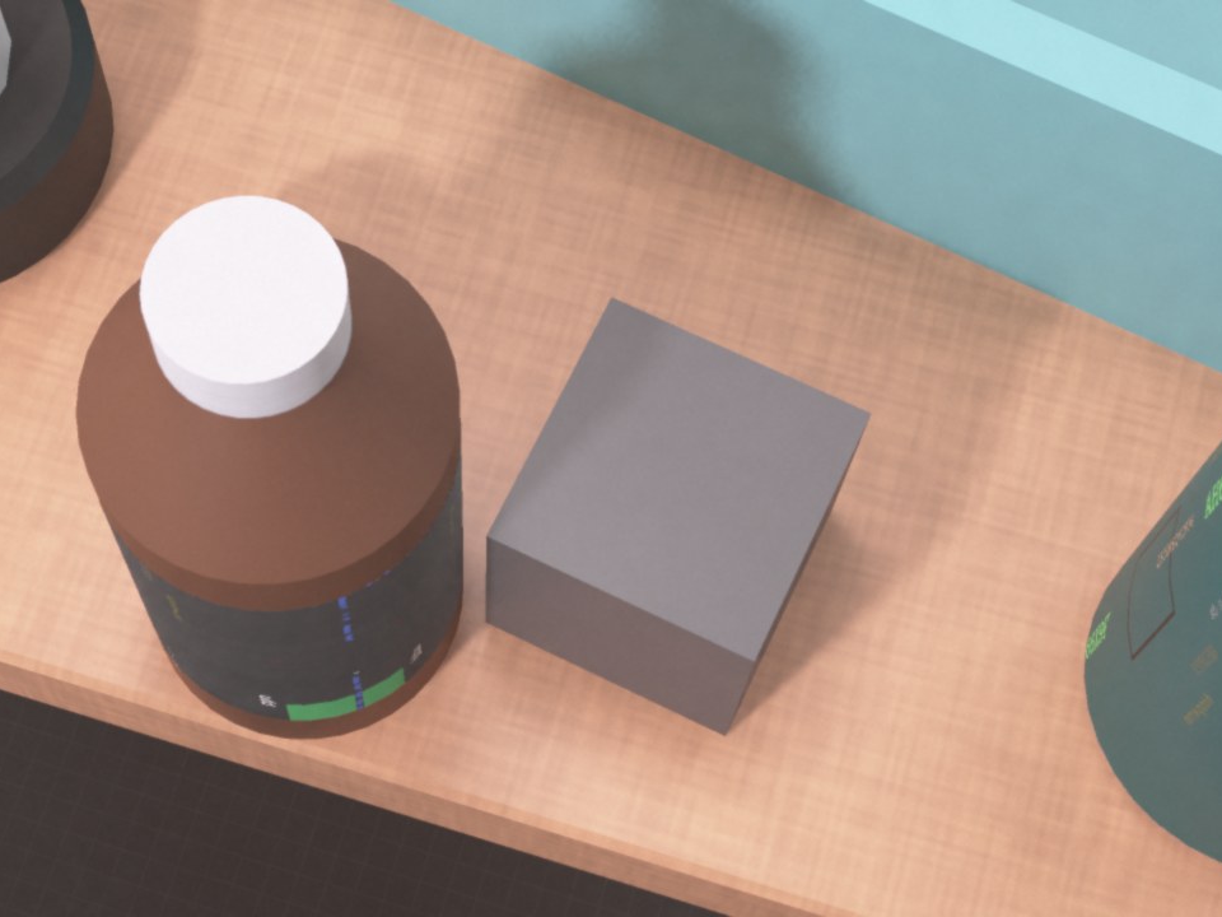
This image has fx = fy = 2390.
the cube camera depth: 42.8 cm
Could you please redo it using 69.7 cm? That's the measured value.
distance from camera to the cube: 69.7 cm
